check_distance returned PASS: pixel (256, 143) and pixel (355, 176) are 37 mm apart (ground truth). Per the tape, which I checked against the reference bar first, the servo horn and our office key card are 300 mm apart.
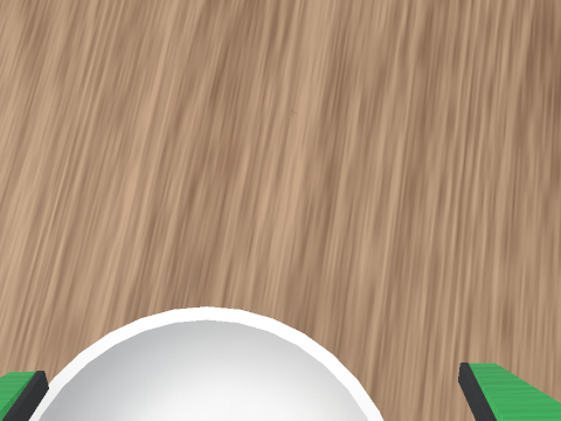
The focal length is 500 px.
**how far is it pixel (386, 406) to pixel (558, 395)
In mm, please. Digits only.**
54

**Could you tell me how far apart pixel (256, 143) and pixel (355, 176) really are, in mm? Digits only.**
37

